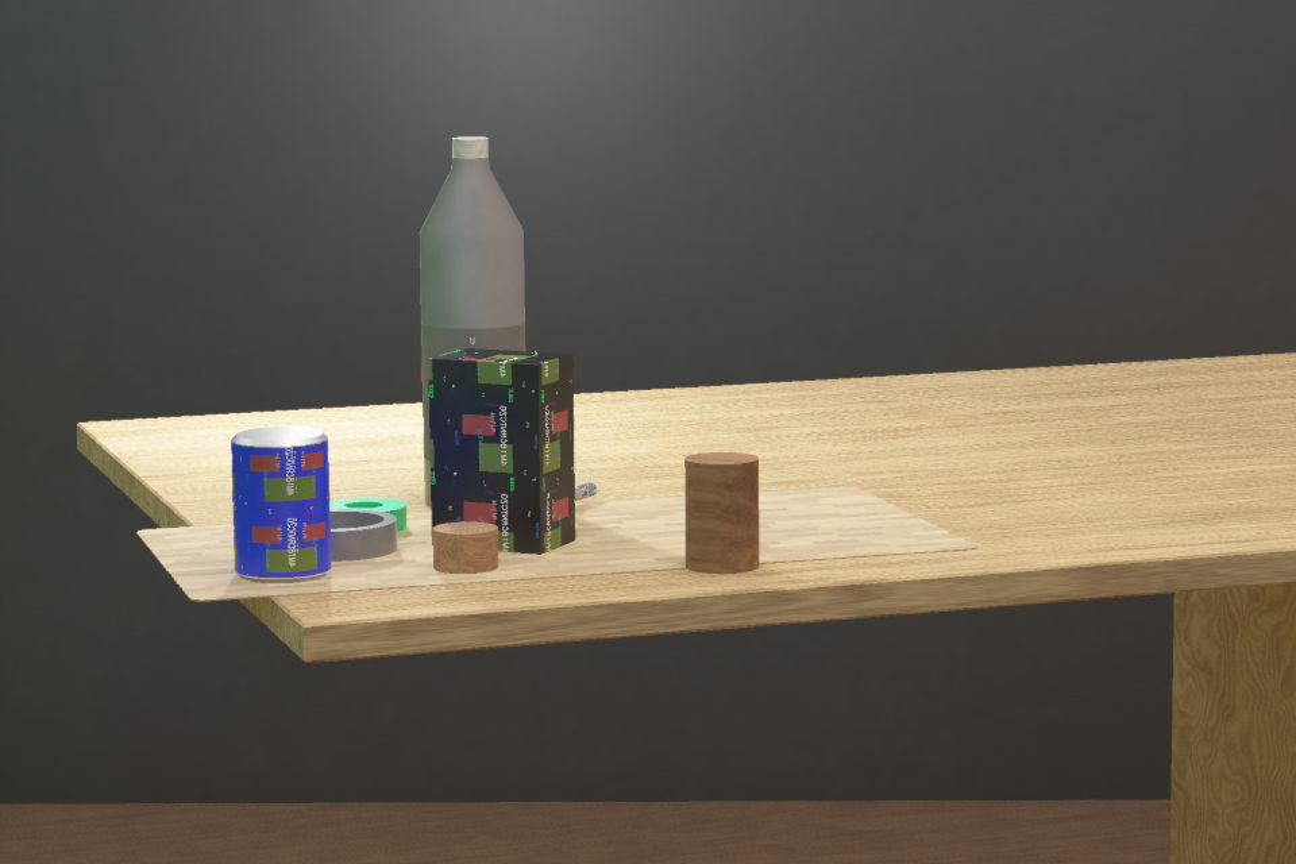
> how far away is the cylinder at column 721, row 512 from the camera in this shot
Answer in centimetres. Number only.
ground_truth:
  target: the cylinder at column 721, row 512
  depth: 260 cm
260
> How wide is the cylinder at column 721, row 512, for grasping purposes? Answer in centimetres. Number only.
6
